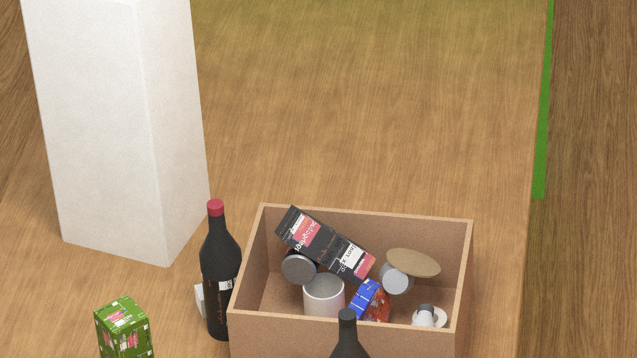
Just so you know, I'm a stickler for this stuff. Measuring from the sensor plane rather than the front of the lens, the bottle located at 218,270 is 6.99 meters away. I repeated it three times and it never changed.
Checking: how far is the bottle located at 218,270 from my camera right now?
6.99 meters.
